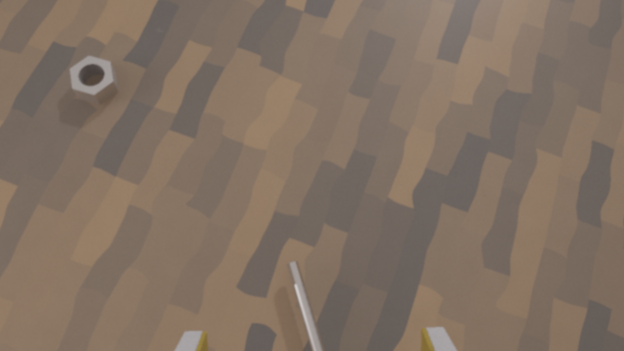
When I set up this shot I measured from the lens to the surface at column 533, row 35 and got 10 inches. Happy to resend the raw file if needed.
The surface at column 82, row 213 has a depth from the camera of 8 inches.
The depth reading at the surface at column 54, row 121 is 9 inches.
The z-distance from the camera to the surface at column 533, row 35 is 10 inches.
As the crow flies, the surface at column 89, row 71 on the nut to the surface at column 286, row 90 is 3 inches.
